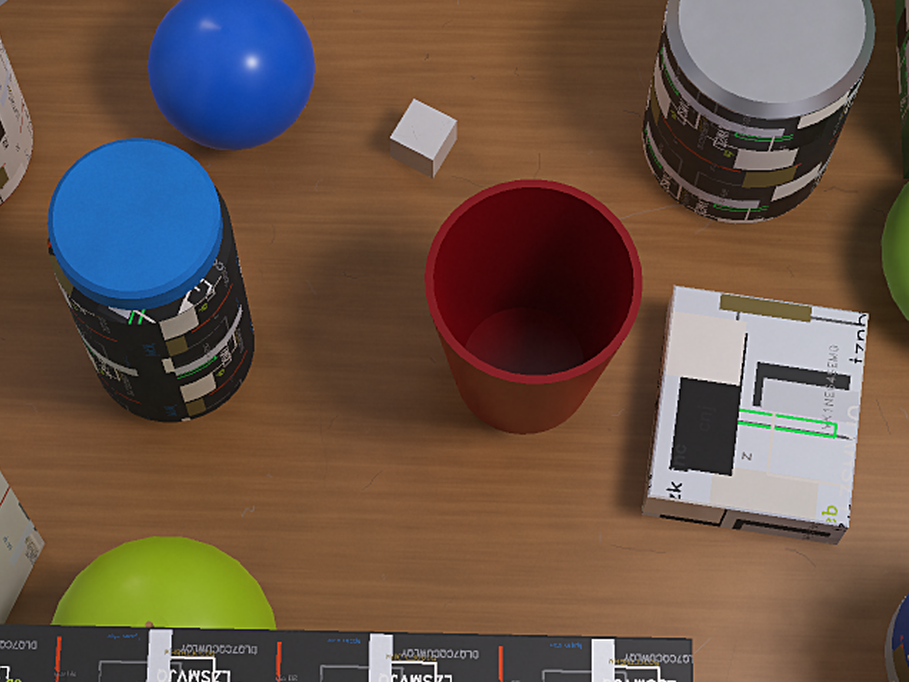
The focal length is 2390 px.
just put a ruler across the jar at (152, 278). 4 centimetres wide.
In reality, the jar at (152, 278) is 4 centimetres wide.
